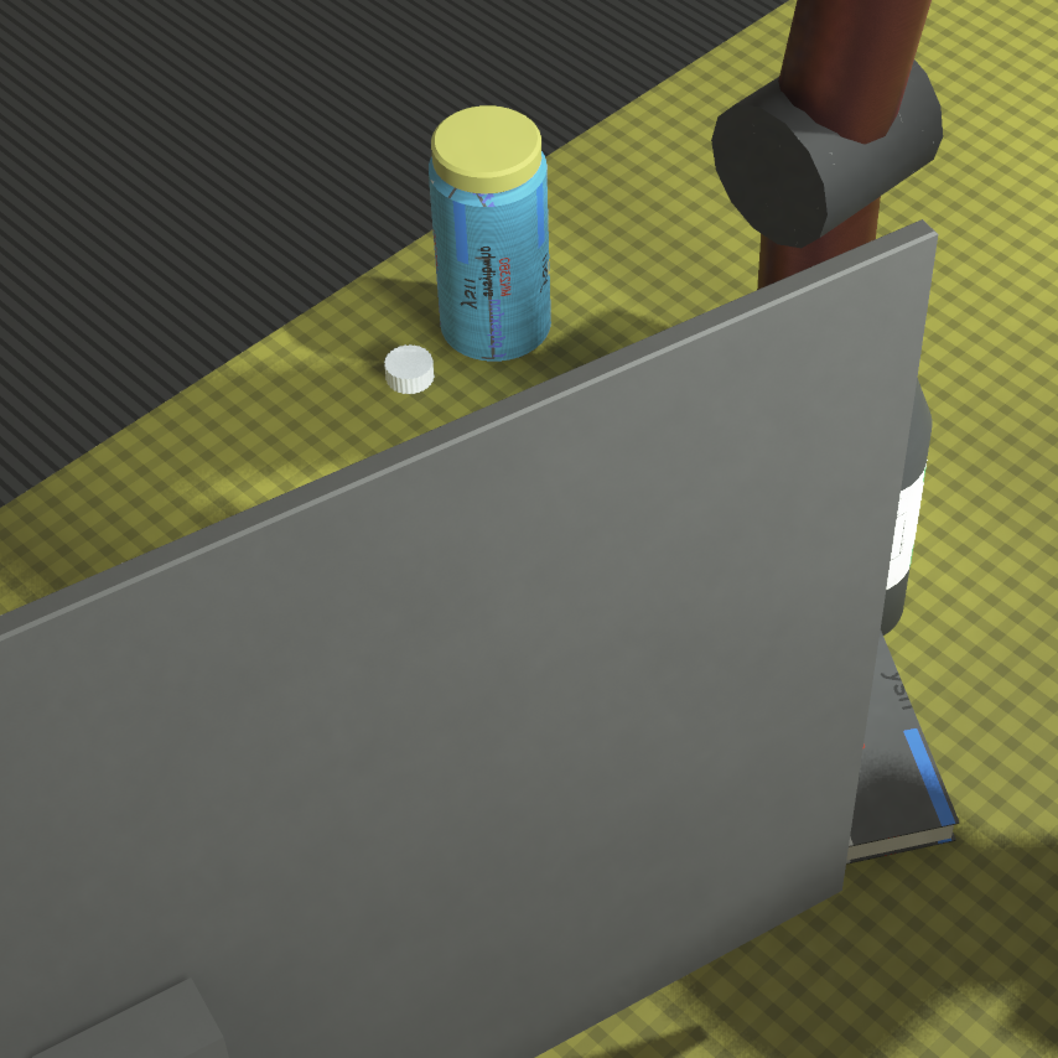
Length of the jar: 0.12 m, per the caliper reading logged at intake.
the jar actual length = 0.12 m
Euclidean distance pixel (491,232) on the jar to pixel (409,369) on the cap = 0.09 m
